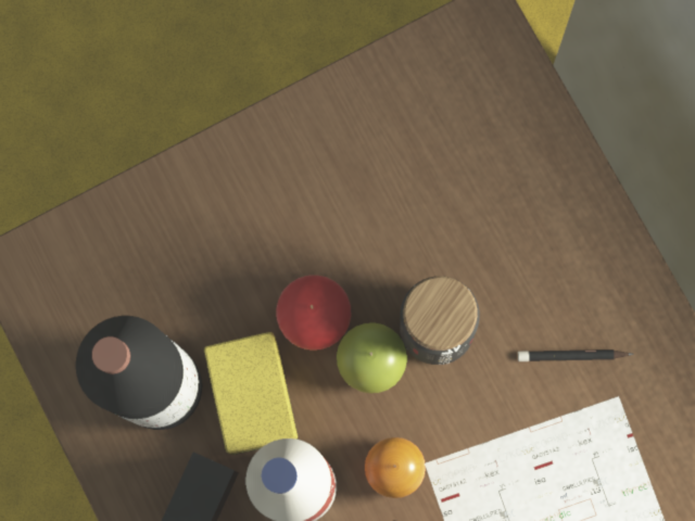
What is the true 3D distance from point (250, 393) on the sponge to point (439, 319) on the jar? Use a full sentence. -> A straight line from point (250, 393) on the sponge to point (439, 319) on the jar would be 0.22 m long.
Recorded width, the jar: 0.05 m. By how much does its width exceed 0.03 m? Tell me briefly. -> That would be 0.02 m.
